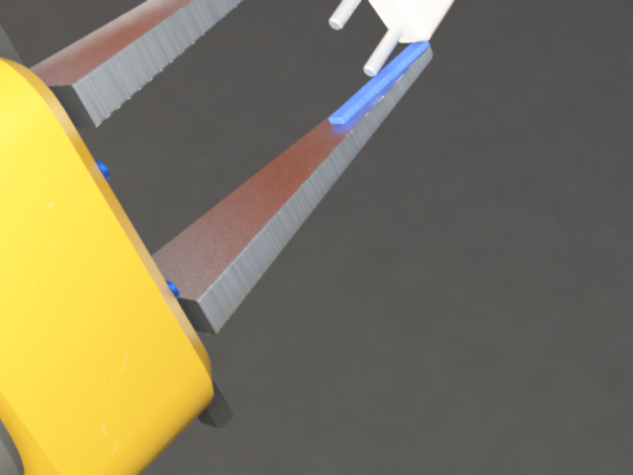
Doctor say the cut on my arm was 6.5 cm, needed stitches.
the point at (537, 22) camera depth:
188.4 cm
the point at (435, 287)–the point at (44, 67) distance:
132.2 cm
